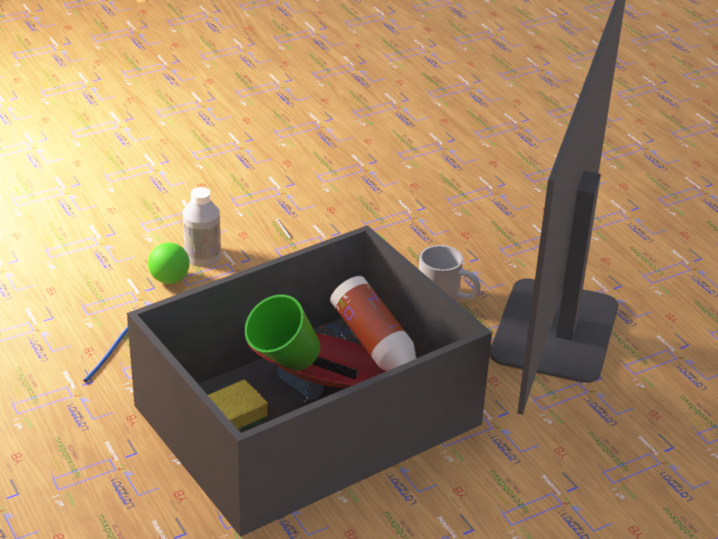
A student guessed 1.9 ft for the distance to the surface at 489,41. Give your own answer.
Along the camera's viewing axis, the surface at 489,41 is 9.8 ft out.
